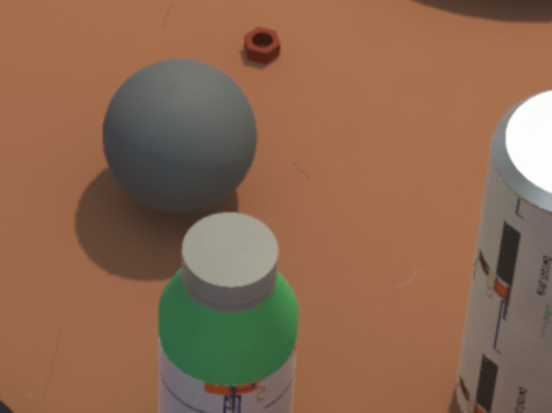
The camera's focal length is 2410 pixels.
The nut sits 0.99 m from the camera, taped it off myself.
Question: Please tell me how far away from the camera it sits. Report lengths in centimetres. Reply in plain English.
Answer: Using the given value, 99 centimeters.

